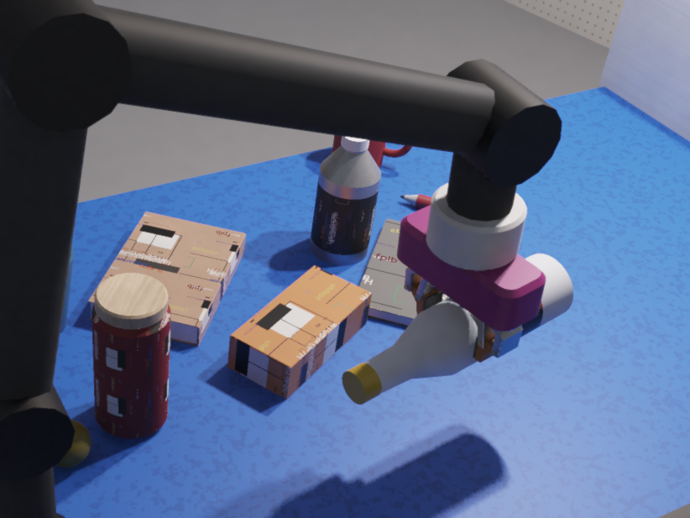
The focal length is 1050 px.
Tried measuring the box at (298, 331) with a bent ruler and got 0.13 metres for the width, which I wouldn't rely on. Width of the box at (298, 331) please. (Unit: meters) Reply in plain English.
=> 0.082 metres, roughly.
